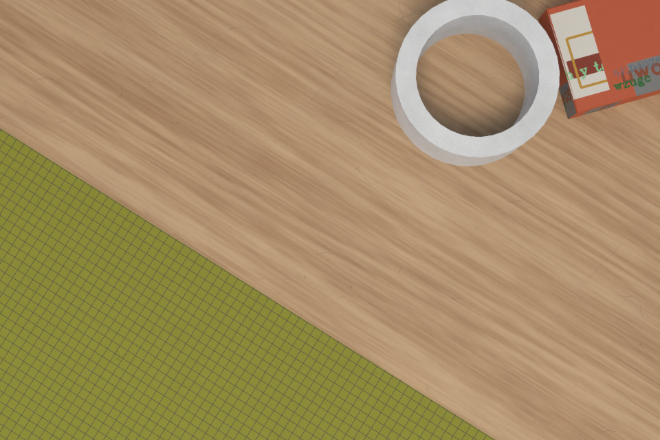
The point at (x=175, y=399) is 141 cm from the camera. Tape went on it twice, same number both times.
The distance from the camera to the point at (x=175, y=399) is 141 cm.
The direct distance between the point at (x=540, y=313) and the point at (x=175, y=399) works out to 80 cm.
